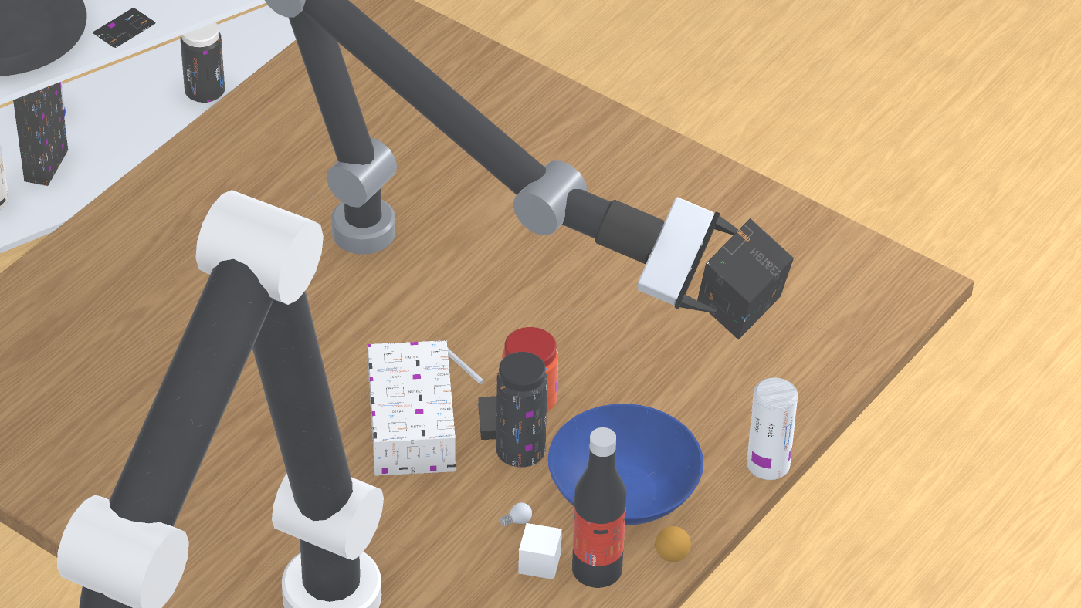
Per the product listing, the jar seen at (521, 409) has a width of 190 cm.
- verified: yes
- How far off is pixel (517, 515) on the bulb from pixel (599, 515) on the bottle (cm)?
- 17 cm.
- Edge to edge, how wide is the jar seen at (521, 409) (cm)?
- That 190 cm doesn't fit this picture. I'd estimate 6 cm.
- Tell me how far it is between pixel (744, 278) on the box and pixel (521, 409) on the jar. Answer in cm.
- 32 cm.
